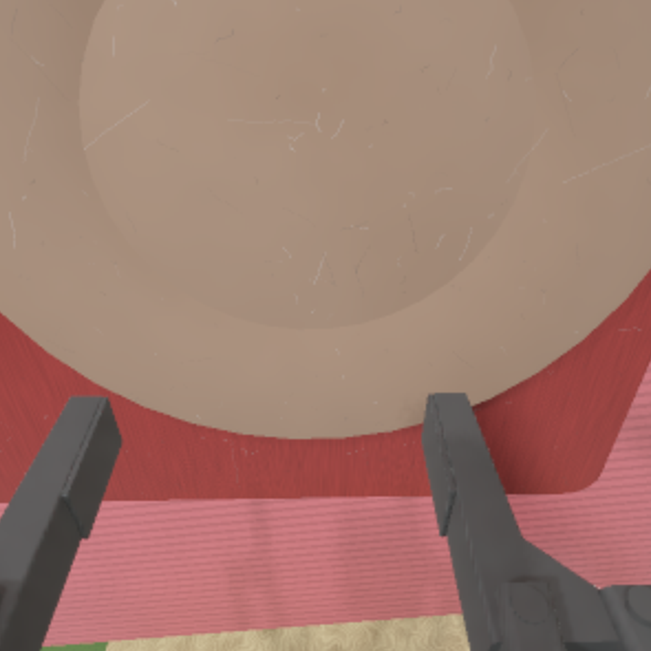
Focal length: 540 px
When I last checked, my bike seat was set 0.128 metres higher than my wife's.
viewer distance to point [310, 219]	0.198 metres.
